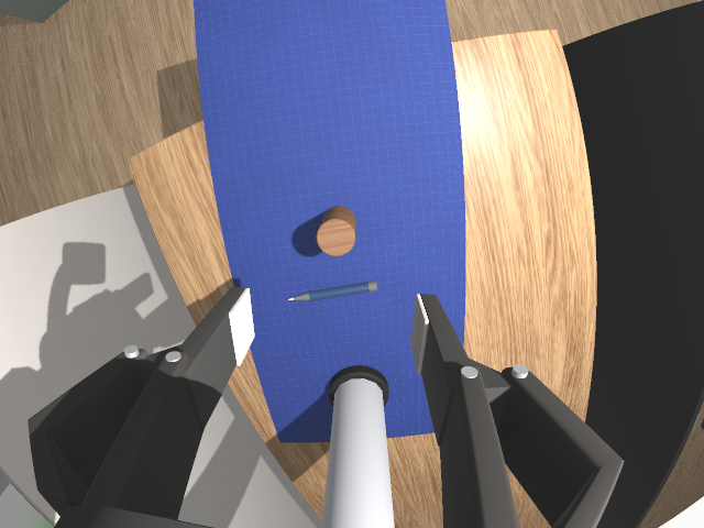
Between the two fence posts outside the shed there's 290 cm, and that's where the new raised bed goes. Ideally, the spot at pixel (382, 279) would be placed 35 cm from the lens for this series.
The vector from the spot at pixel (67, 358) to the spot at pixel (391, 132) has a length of 62 cm.
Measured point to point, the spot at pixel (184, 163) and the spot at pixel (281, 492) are 110 cm apart.
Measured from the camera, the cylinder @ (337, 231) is 35 cm away.
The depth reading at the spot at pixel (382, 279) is 45 cm.
